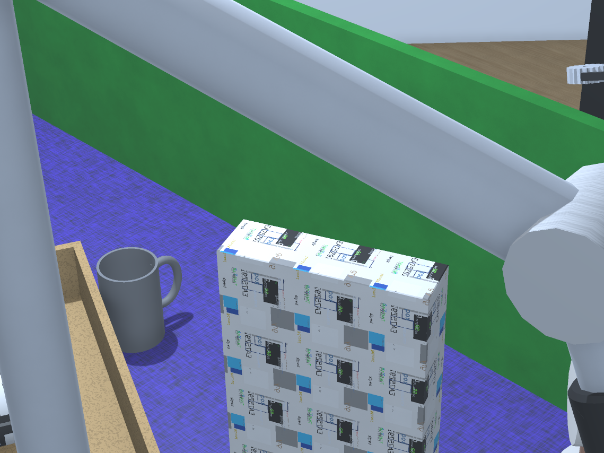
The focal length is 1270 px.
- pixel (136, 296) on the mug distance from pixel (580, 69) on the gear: 56.8 centimeters
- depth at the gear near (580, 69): 145.6 centimeters
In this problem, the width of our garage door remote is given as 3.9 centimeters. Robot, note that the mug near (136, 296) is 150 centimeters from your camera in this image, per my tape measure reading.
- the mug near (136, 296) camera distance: 150 centimeters
